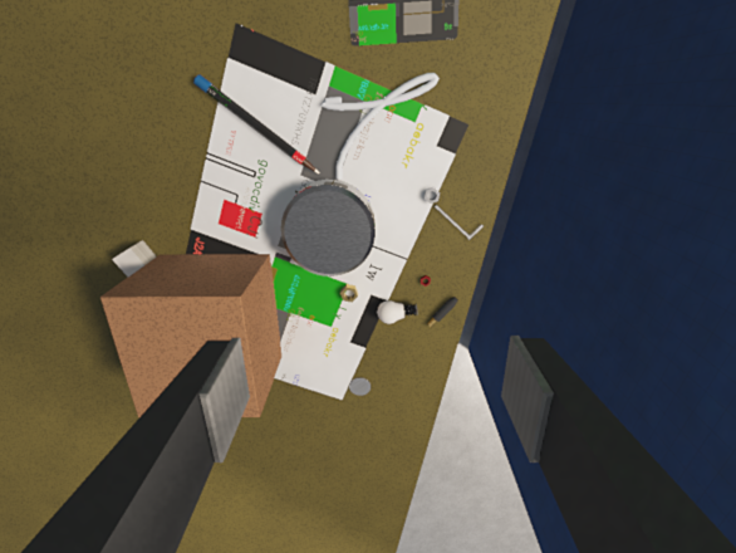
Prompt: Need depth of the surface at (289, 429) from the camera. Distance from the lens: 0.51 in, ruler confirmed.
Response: That 0.51 in doesn't fit this picture. I'd estimate 19.7 in.

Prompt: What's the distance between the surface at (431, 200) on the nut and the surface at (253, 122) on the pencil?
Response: 6.7 in

